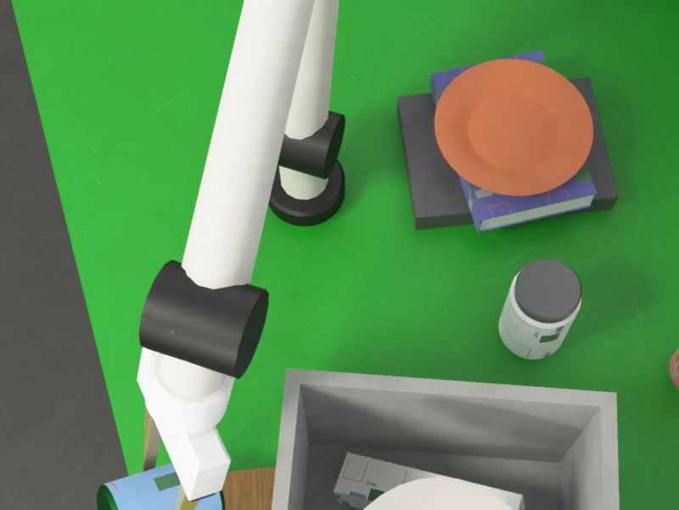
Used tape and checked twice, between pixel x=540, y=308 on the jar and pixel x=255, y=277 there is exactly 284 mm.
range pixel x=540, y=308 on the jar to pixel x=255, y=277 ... 284 mm.
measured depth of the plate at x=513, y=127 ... 1044 mm.
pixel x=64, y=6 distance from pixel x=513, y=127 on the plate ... 511 mm.
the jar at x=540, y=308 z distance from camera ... 919 mm.
